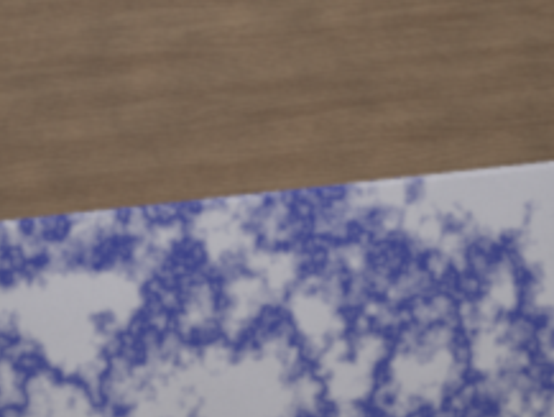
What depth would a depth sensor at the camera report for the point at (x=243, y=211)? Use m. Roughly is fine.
About 0.32 meters.
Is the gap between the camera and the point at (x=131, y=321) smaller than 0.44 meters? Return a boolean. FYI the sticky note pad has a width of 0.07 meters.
True
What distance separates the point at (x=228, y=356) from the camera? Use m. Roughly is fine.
About 0.32 meters.
